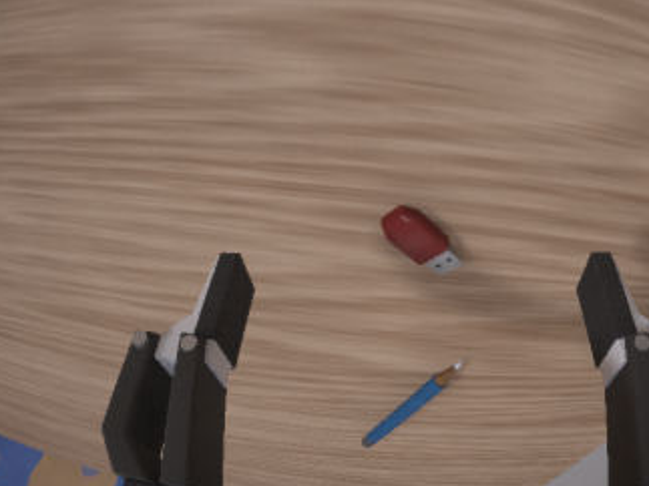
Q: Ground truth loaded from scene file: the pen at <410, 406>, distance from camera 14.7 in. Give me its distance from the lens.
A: 14.7 in
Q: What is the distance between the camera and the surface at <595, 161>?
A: 7.6 in
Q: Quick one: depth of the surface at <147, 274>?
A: 12 in
